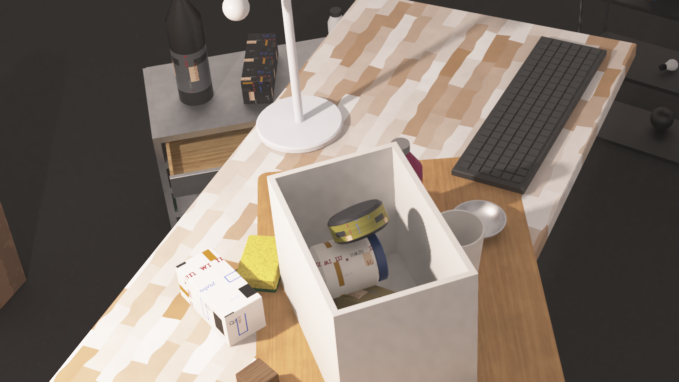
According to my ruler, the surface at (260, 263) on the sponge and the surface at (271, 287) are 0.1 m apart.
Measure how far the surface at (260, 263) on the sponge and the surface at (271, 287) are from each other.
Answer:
0.1 m
